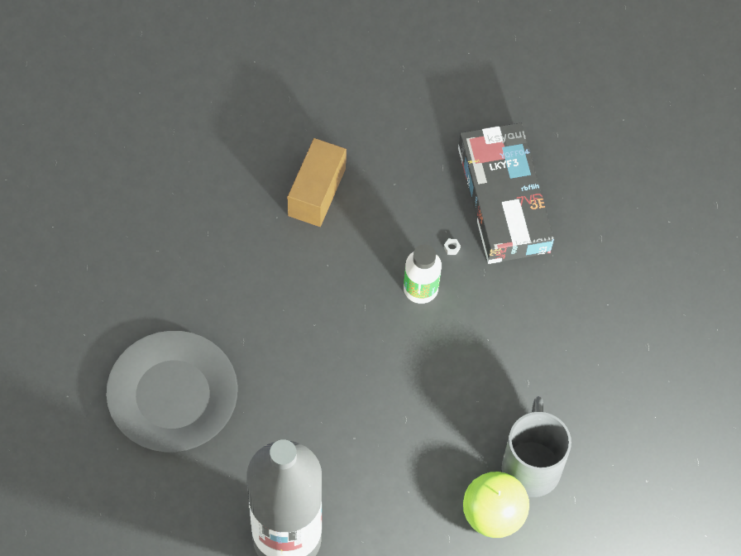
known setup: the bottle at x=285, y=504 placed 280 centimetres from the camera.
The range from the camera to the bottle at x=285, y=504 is 280 centimetres.
